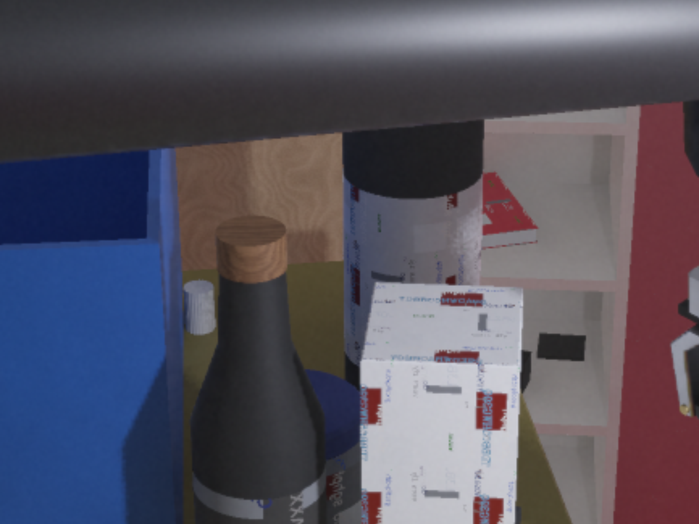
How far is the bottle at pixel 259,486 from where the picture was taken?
87.1 cm.
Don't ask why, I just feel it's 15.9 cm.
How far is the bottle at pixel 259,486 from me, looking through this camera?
87.1 cm.
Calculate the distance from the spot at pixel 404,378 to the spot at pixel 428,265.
24.6 cm.
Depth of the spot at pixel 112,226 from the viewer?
127.1 cm.
